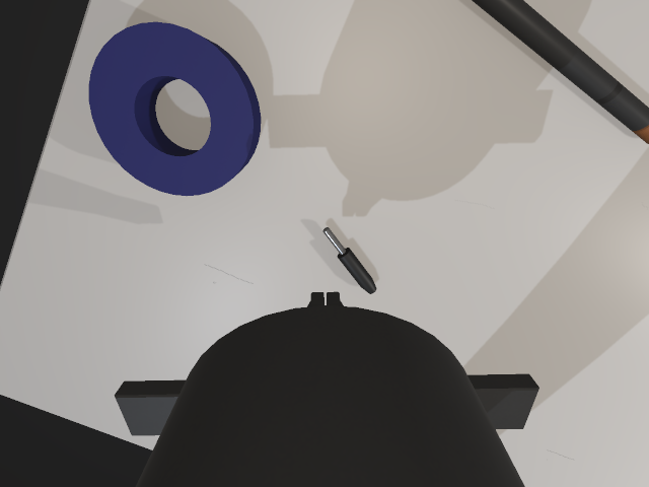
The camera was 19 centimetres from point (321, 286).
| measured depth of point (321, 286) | 19 centimetres |
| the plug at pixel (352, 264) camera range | 17 centimetres |
